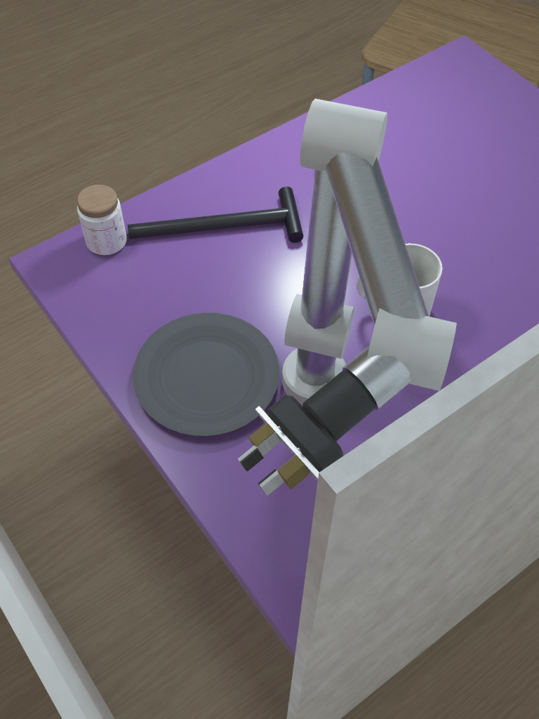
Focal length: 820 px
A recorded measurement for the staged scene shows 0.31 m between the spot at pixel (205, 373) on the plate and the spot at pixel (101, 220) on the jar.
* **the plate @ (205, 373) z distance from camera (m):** 1.275
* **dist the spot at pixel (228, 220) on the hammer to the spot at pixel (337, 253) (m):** 0.458
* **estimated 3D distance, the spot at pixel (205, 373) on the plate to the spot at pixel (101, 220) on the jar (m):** 0.31
